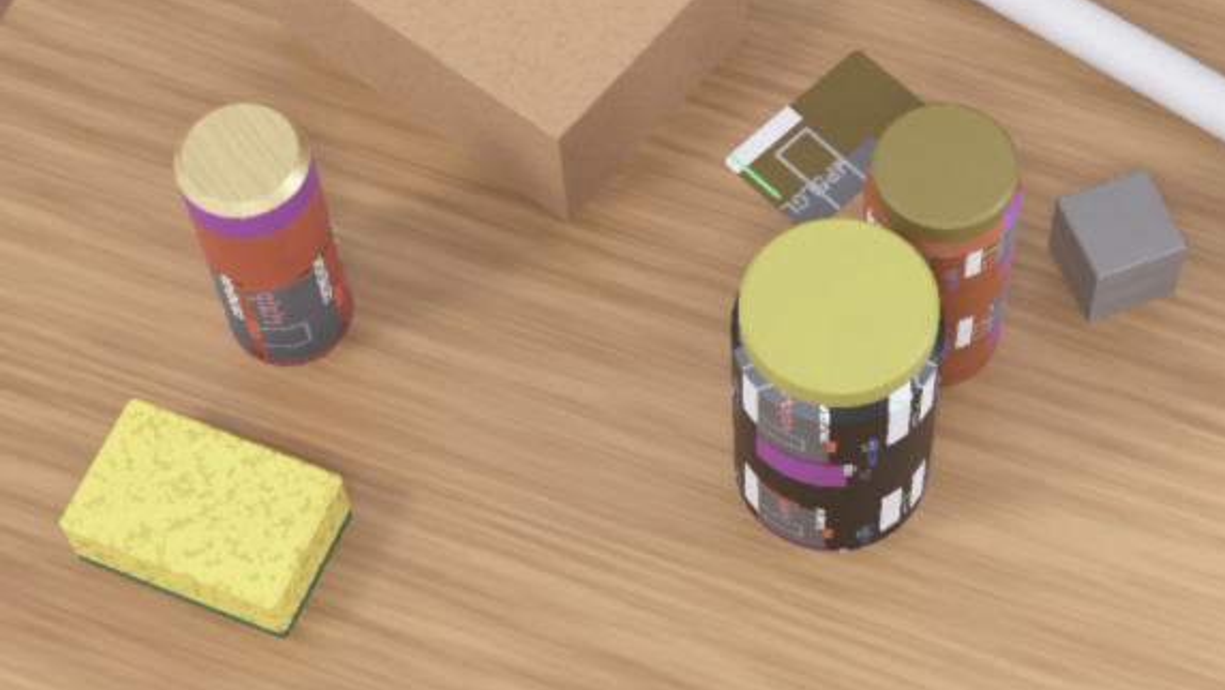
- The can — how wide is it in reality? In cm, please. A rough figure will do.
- 5 cm.
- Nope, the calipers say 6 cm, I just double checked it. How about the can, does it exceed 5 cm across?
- Yes.
